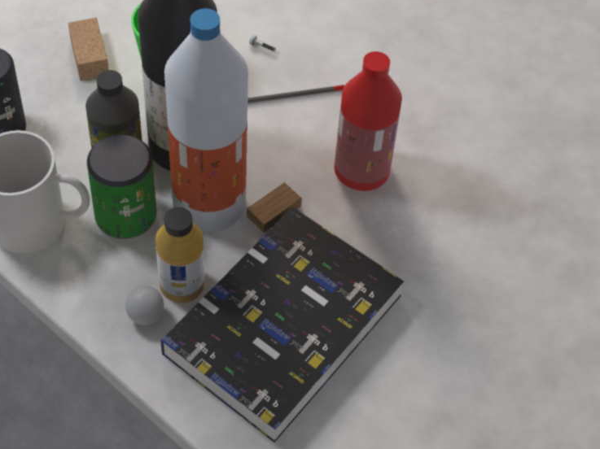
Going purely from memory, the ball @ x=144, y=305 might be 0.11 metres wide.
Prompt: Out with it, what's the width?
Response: Approximately 0.04 metres.

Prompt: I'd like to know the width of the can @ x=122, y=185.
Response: Approximately 0.07 metres.

